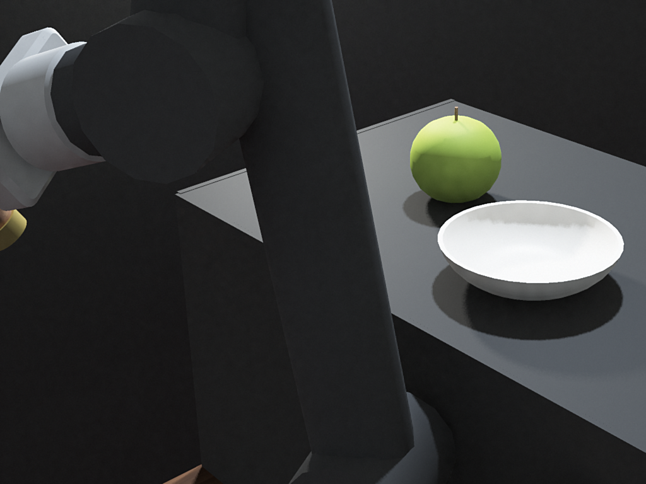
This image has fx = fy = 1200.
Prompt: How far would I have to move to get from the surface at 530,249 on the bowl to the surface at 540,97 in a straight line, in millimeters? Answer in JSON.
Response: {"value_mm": 736}

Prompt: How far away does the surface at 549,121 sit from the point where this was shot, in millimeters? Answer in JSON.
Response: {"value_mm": 1561}

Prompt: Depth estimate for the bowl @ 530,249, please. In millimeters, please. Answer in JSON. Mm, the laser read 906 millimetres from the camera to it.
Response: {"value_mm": 906}

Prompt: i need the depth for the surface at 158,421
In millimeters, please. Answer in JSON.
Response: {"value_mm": 1402}

